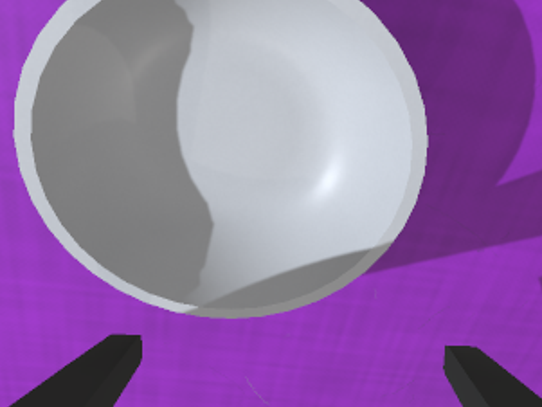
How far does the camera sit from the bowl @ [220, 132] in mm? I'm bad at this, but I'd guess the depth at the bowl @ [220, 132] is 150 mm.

118 mm

